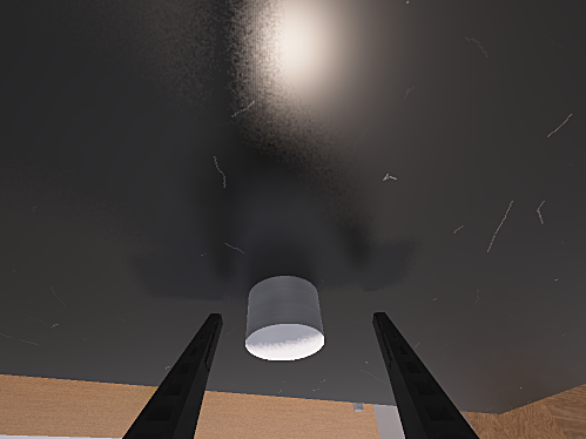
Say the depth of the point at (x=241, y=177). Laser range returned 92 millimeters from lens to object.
92 millimeters
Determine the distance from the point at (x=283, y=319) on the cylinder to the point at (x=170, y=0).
~103 millimeters
